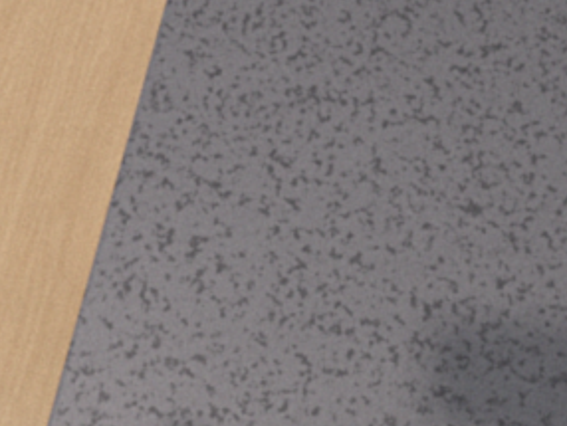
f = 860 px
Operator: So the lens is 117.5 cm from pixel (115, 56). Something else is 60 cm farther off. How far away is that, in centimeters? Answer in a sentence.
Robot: That comes to 177.5 cm.
